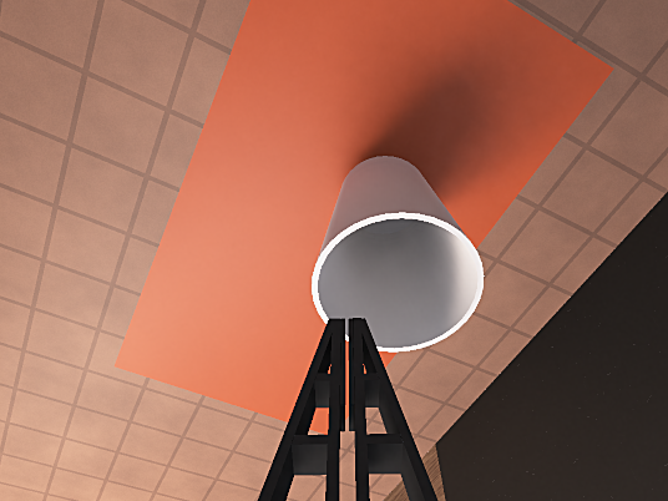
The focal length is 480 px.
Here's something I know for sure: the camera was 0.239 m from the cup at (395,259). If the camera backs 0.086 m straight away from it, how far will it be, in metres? 0.325 m
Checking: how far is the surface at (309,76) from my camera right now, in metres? around 0.217 m
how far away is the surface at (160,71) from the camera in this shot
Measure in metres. around 0.218 m
